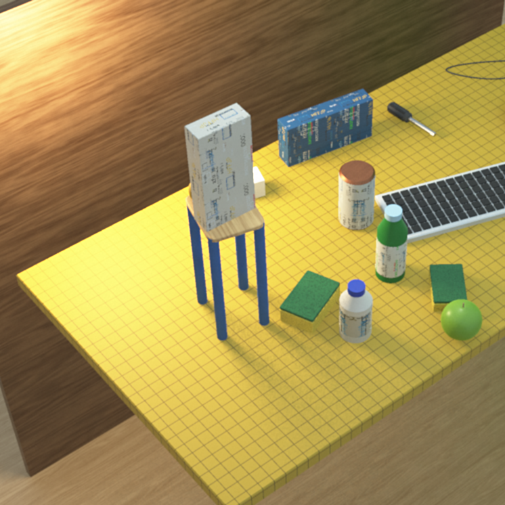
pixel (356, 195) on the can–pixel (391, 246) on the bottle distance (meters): 0.14
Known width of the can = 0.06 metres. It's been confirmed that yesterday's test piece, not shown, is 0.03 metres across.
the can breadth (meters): 0.06
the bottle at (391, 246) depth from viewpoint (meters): 2.05
